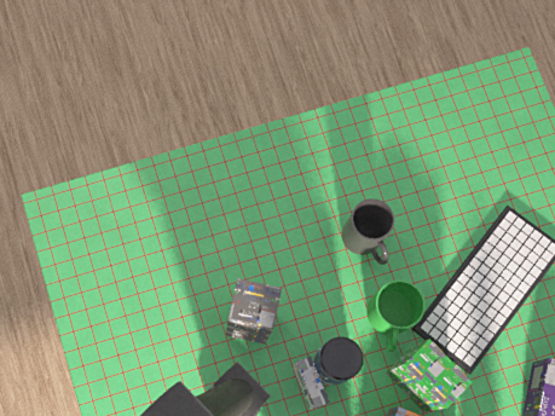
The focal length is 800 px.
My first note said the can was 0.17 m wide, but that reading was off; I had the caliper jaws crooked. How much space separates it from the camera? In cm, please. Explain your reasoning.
Actual size: about 8.1 cm
Opposite edges: (317, 370), (360, 349)
Size in the image = sqrt((360 - 317)^2 + (370 - 349)^2) = 48 px
Distance from the camera = focal length * actual size / size in the image = 800 * 8.1 / 48 = 135.0 cm
